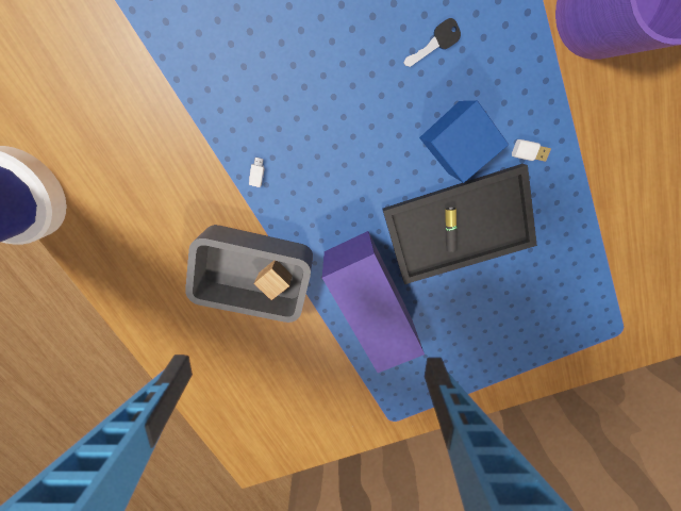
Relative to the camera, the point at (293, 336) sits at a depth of 16.1 in.
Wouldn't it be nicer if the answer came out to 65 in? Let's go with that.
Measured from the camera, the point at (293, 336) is 16.1 in away.
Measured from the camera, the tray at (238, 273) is 14.6 in away.
